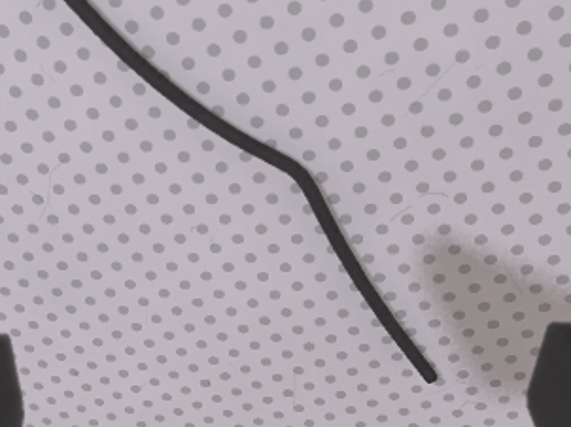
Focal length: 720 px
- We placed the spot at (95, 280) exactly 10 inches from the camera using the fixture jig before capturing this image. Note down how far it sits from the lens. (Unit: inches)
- 10 inches
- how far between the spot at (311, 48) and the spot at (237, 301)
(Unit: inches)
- 3.8 inches
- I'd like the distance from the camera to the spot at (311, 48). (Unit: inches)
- 8.1 inches
